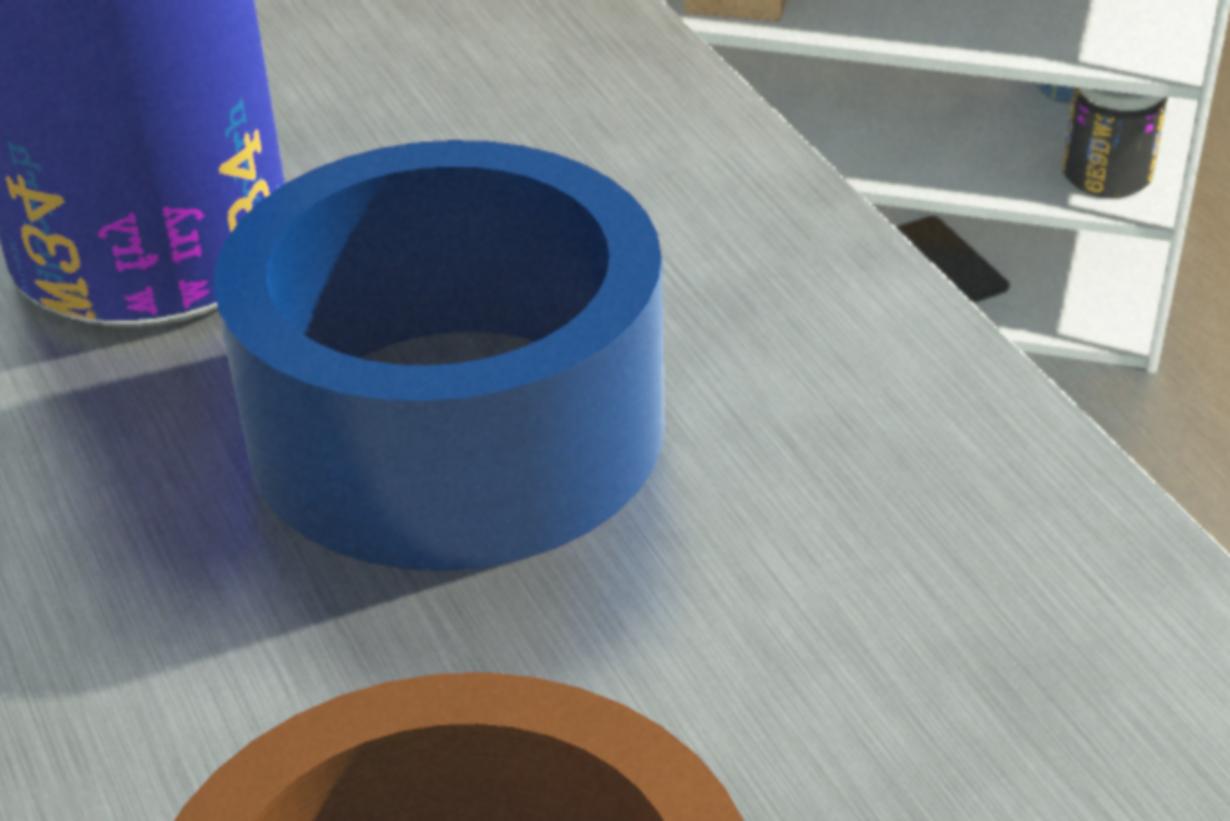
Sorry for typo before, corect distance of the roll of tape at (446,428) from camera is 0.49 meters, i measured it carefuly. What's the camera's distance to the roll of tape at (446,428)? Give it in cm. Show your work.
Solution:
Depth = 49.0 cm (given)
So the depth is 49.0 cm.
